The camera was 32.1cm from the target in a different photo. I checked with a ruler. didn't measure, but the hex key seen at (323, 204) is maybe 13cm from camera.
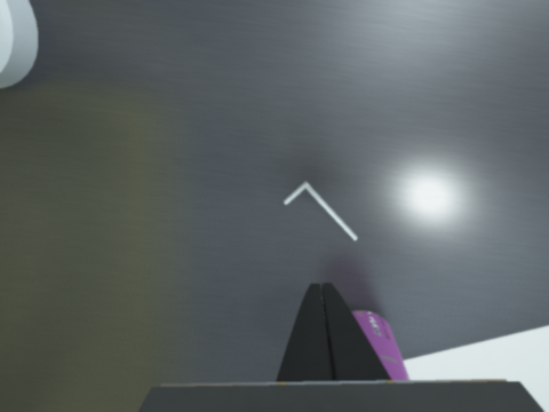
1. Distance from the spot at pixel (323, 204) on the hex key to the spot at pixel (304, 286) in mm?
85
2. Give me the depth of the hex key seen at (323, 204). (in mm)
230
